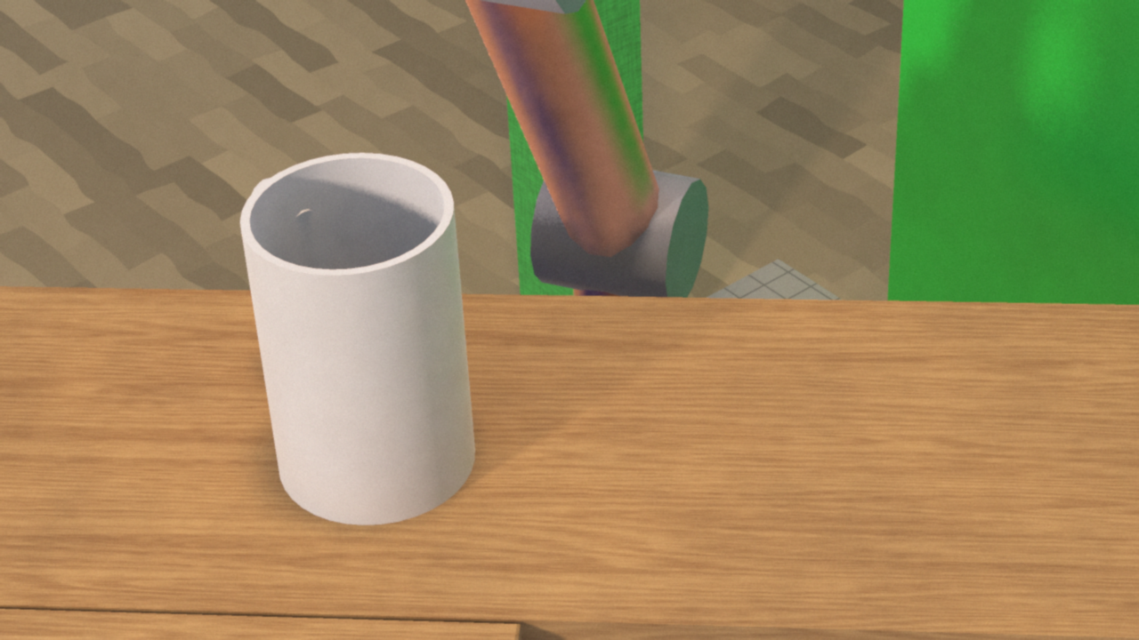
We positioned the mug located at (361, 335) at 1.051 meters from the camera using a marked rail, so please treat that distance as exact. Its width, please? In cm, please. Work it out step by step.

Depth = 105.1 cm (your figure)
Endpoints: (260, 353), (464, 324)
Apparent size = sqrt((464 - 260)^2 + (353 - 324)^2) = 206 px
Focal length ≈ 2290 px
Physical size = depth * apparent size / focal length = 105.1 * 206 / 2290 = 9.5 cm
